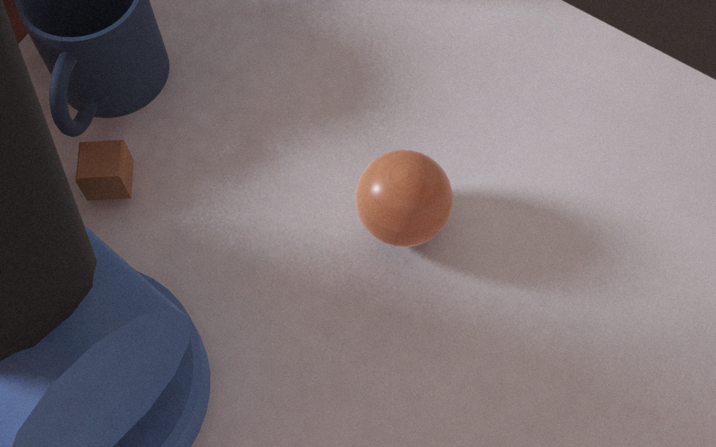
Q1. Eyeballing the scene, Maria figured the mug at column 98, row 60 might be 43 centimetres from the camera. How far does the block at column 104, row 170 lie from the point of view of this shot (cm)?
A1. approximately 54 centimetres

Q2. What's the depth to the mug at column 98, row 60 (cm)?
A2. approximately 54 centimetres

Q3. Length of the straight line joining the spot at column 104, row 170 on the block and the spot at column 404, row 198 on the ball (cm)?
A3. approximately 18 centimetres

